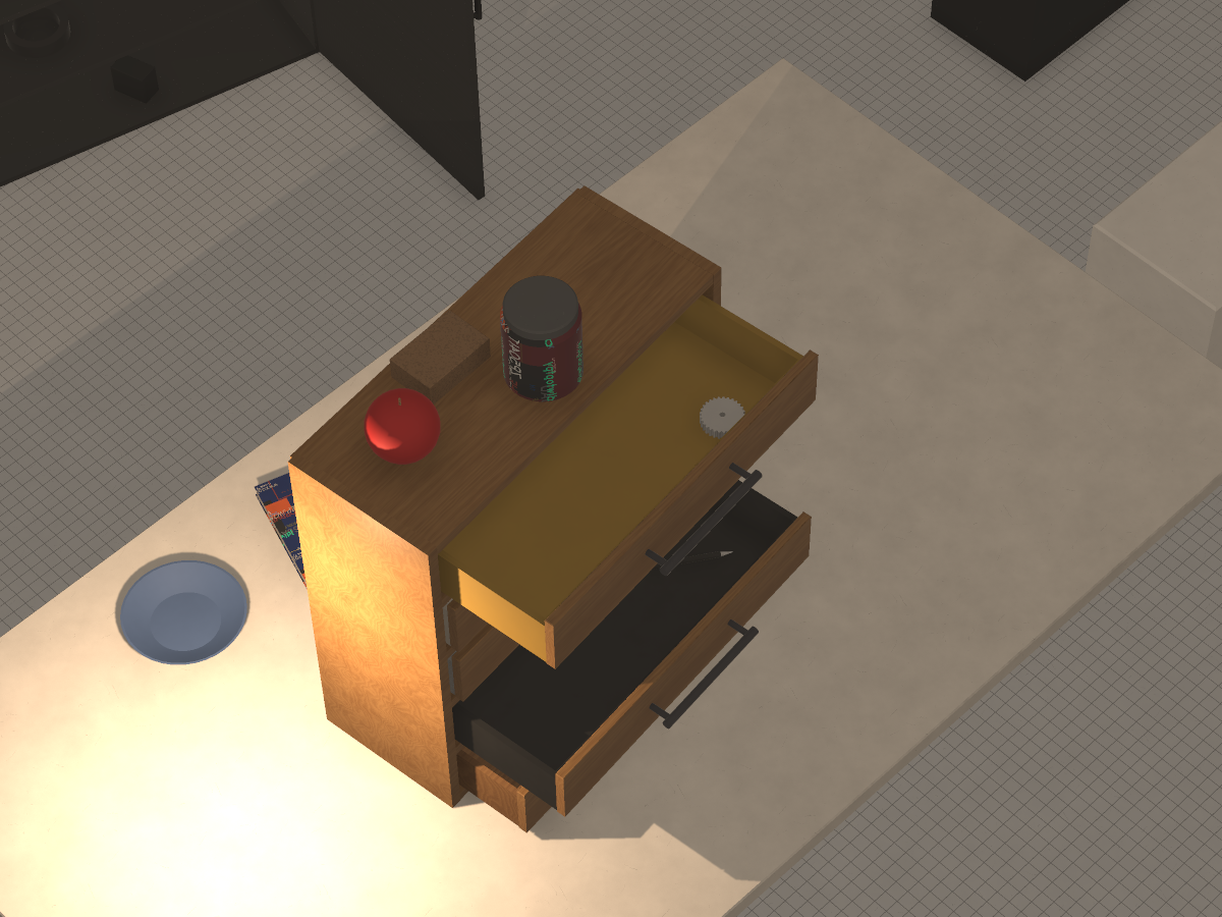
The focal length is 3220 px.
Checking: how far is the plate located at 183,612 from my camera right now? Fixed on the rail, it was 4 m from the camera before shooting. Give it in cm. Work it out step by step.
Distance ~ 400.0 cm (your figure)
No estimate is needed, so the answer is 400.0 cm.
